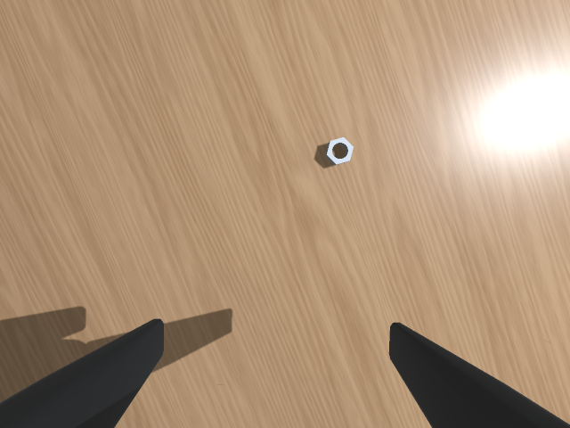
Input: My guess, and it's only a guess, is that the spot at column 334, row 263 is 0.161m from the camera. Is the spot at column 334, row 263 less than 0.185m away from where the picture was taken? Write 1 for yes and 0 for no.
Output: 0
